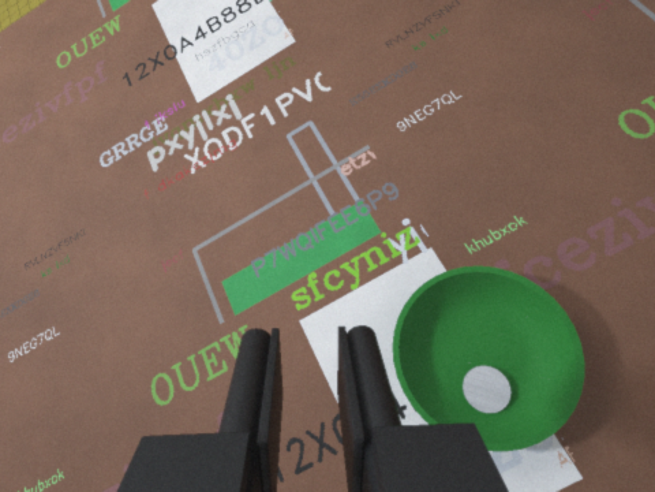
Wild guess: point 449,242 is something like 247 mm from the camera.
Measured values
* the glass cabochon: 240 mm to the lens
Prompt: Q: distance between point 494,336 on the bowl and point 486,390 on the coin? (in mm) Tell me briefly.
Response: They're about 25 mm apart.

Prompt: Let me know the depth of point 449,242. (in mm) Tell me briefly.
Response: The depth is 203 mm.

